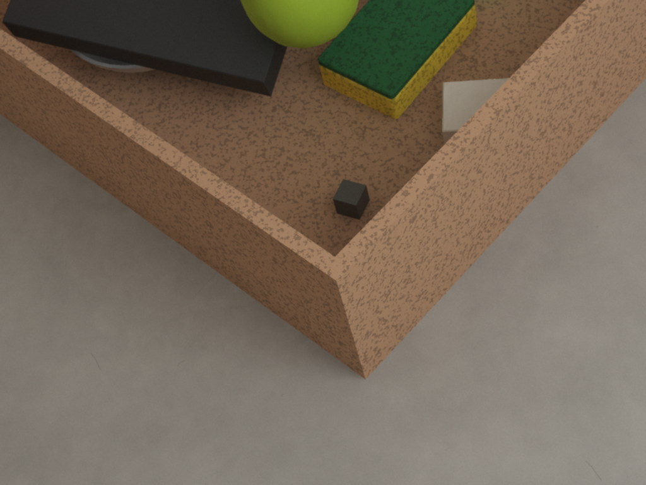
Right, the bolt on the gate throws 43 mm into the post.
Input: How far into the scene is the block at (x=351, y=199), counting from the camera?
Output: 1004 mm
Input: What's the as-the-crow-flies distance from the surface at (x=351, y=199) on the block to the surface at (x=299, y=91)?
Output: 121 mm
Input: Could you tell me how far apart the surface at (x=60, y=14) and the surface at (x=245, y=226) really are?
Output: 274 mm
